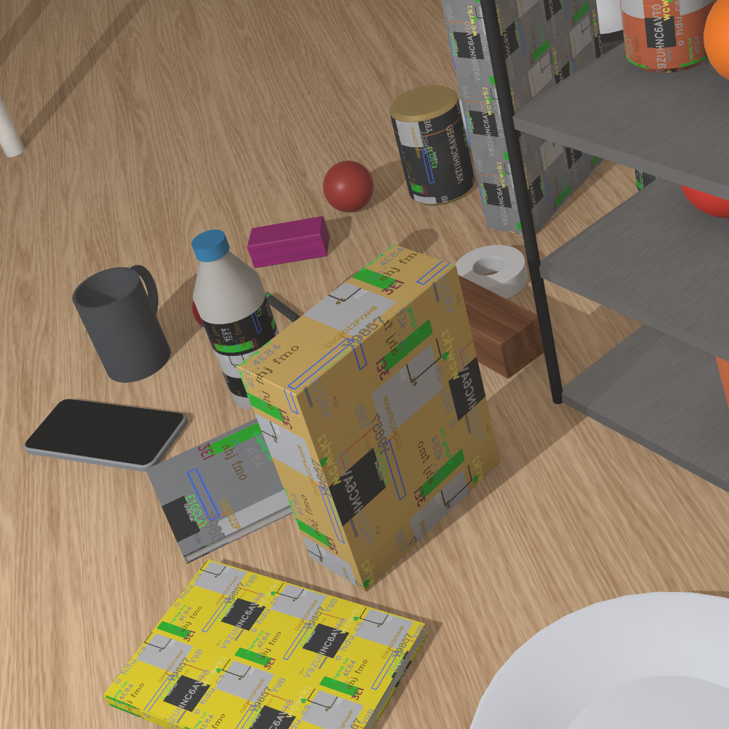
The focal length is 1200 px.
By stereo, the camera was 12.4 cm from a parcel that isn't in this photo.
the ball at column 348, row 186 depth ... 129.4 cm.
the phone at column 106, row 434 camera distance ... 110.9 cm.
